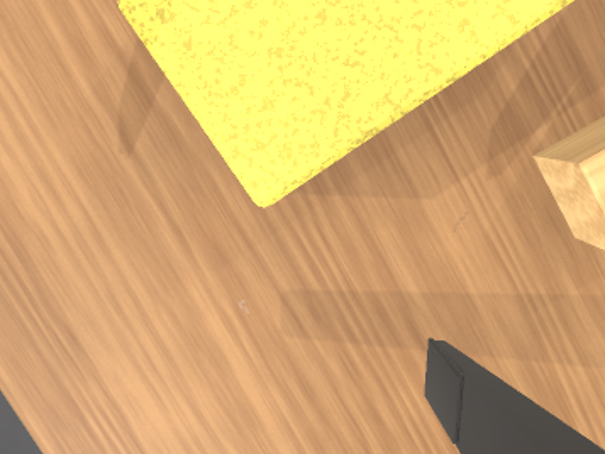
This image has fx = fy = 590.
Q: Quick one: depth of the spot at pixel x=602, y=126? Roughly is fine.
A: 7 in
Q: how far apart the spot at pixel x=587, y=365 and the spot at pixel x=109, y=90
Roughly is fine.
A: 7 in
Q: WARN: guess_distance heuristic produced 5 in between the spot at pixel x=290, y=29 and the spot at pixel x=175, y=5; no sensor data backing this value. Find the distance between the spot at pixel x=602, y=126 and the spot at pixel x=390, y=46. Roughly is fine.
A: 3 in
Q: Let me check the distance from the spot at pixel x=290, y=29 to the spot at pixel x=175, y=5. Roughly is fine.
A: 1 in
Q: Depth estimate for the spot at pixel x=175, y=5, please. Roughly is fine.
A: 5 in
